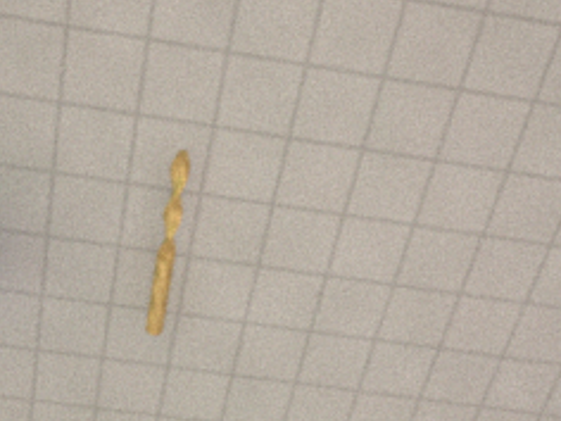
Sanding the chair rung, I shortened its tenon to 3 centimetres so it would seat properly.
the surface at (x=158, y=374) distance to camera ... 23 centimetres
